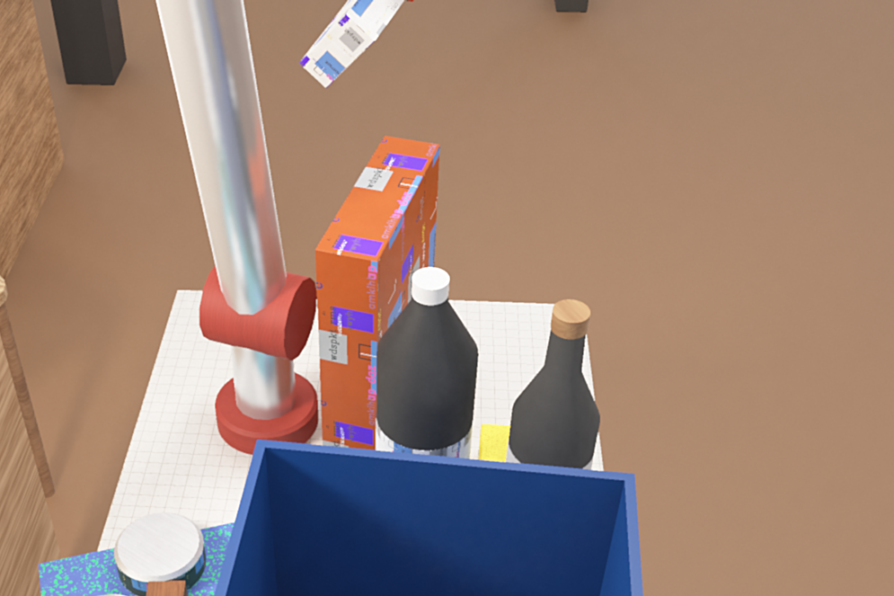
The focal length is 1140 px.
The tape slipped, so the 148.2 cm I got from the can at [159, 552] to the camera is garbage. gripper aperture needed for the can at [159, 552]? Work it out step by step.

Distance ≈ 107.6 cm
Opposite edges: (116, 562), (203, 545)
Apparent size = √((203 − 116)² + (562 − 545)²) = 89 px
True size = distance × apparent size / focal length = 107.6 × 89 / 1140 = 8.4 cm
